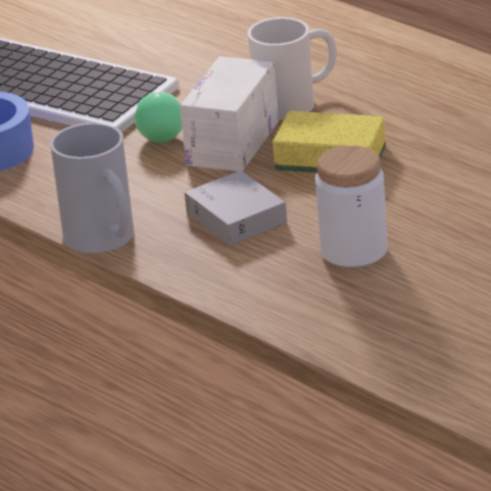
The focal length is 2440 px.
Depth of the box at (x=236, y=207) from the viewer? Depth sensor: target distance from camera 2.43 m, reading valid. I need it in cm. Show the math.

Depth ~ 243.0 cm (your figure)
There's nothing to calculate: the depth is 243.0 cm.
